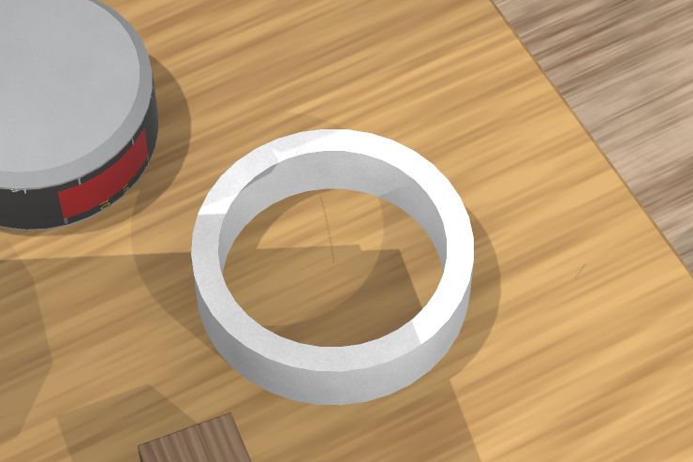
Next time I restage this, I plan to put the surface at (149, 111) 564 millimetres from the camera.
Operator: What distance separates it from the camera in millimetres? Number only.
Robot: 707
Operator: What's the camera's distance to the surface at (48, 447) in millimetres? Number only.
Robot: 671
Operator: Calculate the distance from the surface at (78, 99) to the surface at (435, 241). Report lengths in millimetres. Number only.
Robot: 132
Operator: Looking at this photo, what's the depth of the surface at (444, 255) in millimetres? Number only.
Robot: 696
